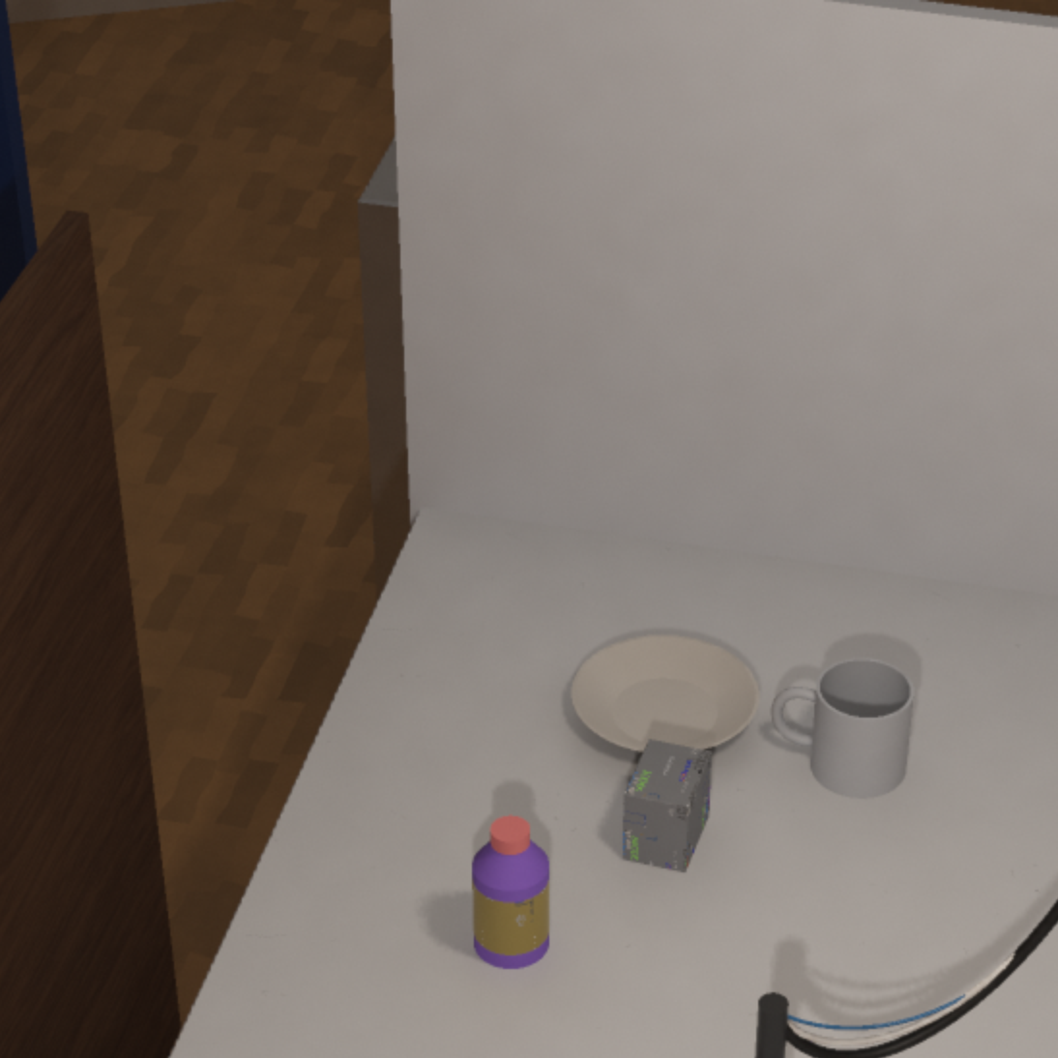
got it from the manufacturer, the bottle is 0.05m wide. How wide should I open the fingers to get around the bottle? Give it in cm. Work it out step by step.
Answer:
Physical span: about 5.0 cm, as given
No estimate is needed, so the answer is 5.0 cm.
